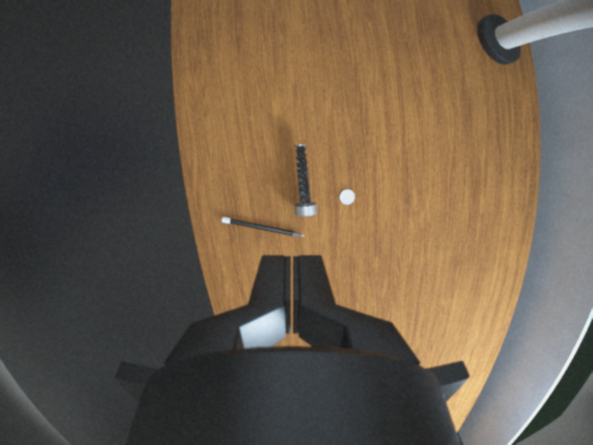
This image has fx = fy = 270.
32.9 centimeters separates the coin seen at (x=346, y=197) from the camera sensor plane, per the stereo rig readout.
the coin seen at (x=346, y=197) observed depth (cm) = 32.9
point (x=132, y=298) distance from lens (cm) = 116.1
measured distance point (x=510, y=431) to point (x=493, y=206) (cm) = 57.7
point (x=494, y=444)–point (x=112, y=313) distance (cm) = 175.6
